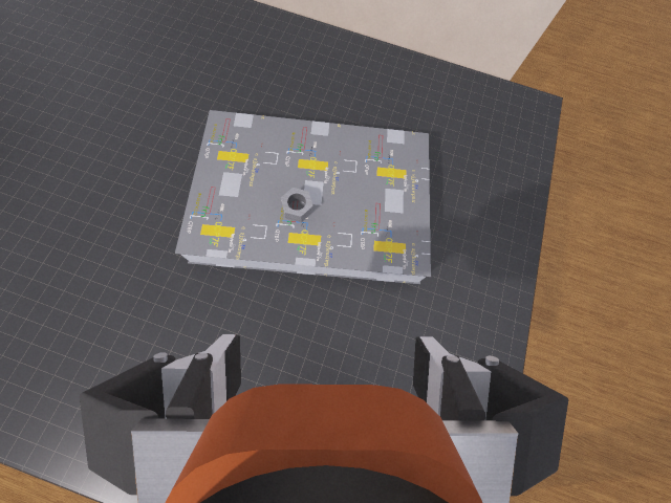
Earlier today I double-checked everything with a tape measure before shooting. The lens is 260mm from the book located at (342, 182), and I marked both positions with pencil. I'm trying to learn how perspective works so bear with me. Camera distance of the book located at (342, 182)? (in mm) From what you told me, 260 millimetres.
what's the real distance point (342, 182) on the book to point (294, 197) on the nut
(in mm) Straight line: 41 millimetres.
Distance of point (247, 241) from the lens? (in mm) 240 millimetres.
